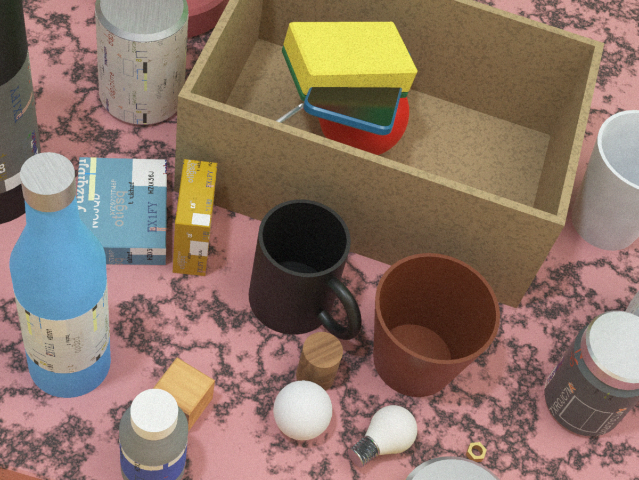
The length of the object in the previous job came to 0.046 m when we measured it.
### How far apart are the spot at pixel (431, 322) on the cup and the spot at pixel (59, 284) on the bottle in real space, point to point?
0.312 m

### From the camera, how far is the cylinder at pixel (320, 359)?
0.774 m

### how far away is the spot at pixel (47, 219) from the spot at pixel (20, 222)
0.252 m

